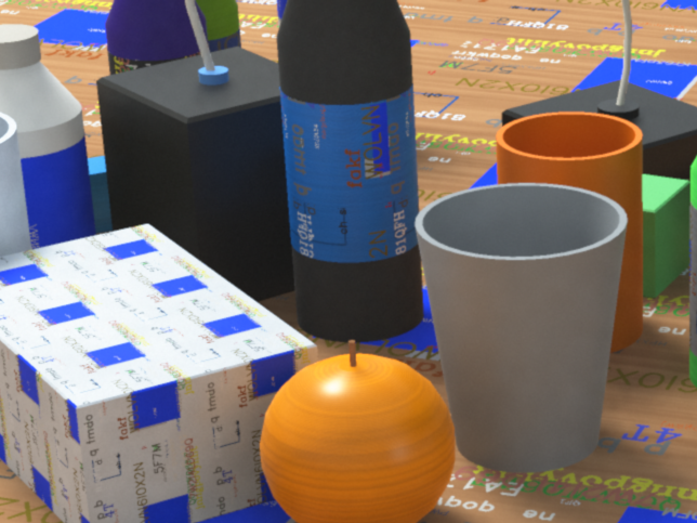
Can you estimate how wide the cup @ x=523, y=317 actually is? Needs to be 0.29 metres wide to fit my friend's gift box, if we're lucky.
0.074 metres.

